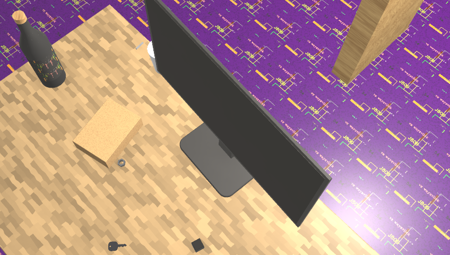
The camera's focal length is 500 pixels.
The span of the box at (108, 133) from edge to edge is 16.6 cm.
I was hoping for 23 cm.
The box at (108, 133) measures 16.6 cm across.
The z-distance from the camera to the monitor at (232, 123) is 117.1 cm.
